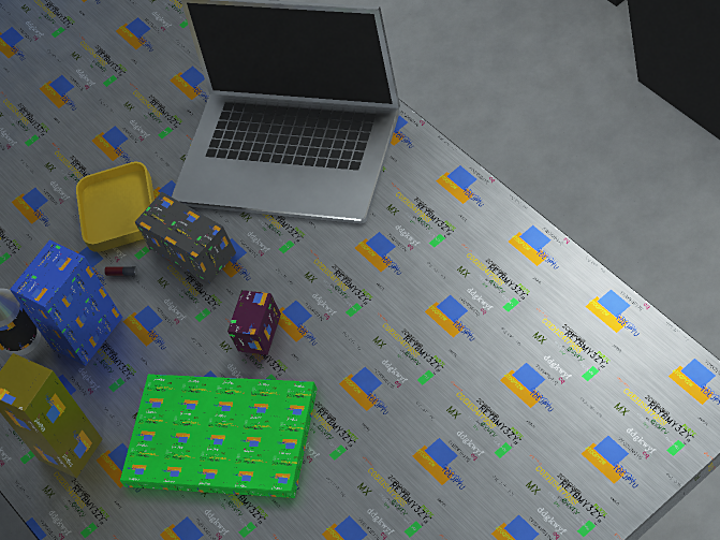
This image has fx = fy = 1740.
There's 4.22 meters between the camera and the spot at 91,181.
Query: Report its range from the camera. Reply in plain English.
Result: The answer is 4.22 meters.
